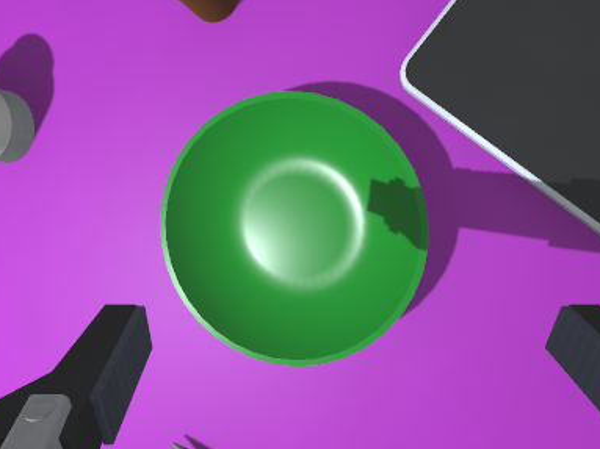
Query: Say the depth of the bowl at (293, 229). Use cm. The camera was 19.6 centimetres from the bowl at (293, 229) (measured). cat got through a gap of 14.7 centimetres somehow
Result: 19.6 centimetres.
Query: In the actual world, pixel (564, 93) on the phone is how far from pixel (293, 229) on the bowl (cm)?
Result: 12.8 centimetres.
